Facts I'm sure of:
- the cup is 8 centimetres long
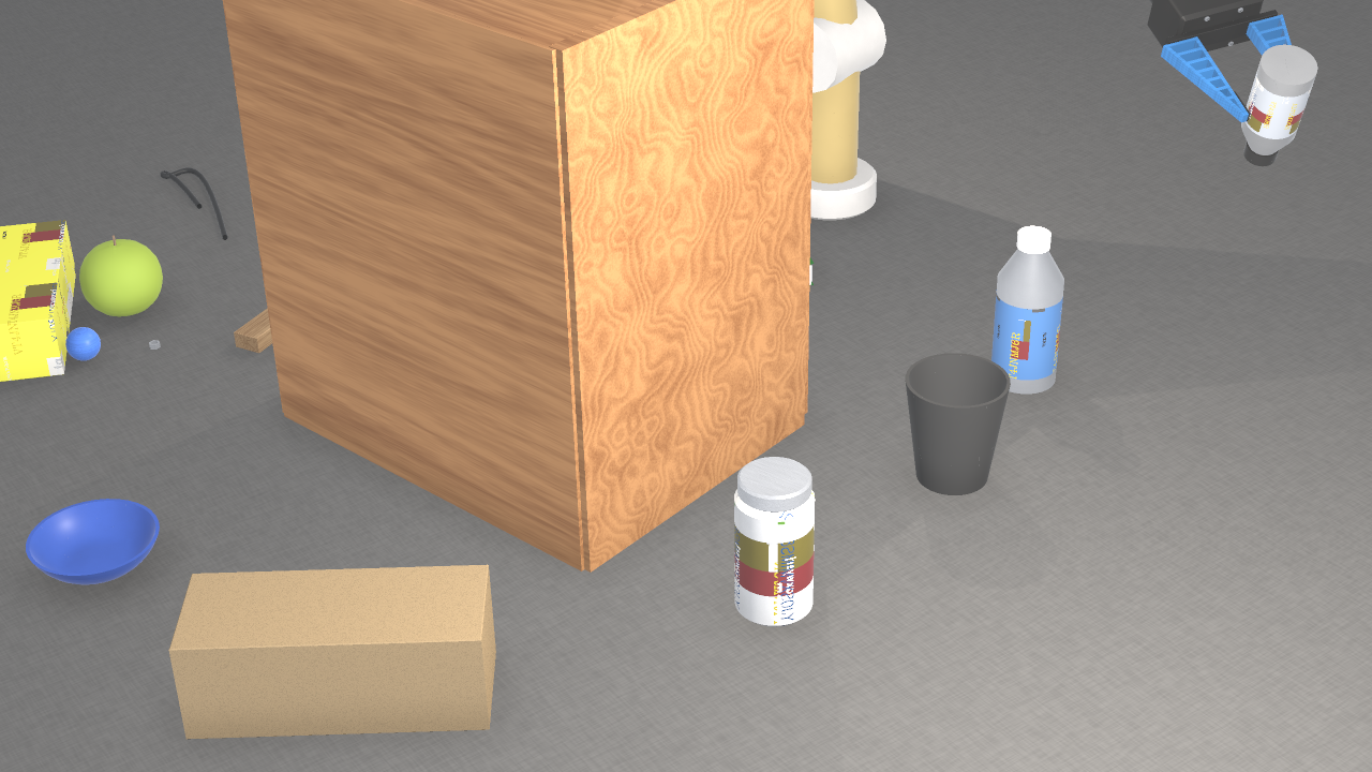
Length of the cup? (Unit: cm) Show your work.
Actual size = 8.0 cm, as given
There's nothing to calculate: the length is 8.0 cm.
